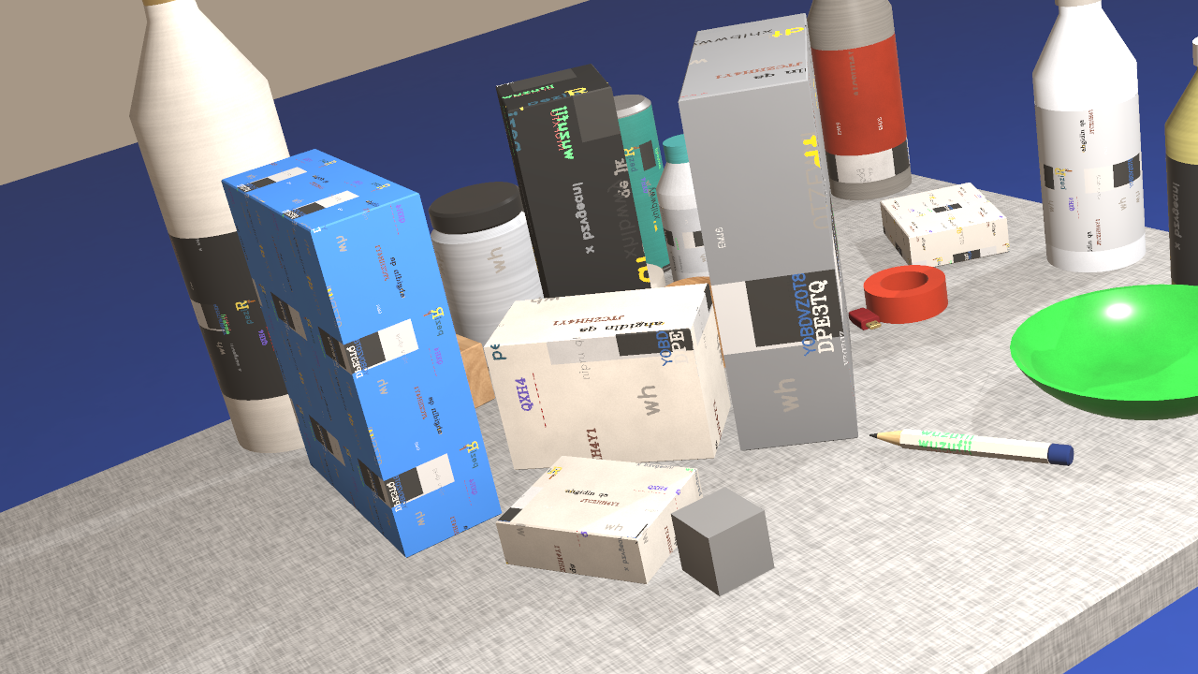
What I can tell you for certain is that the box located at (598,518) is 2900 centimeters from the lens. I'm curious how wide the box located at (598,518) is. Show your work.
2900 centimeters can't be right, so I'll go by the picture.
Depth: about 75.8 cm
Opposite edges: (509, 510), (672, 526)
Apparent size = sqrt((672 - 509)^2 + (526 - 510)^2) = 164 px
Focal length: about 1440 px
Actual size = depth * apparent size / focal length = 75.8 * 164 / 1440 = 8.6 cm
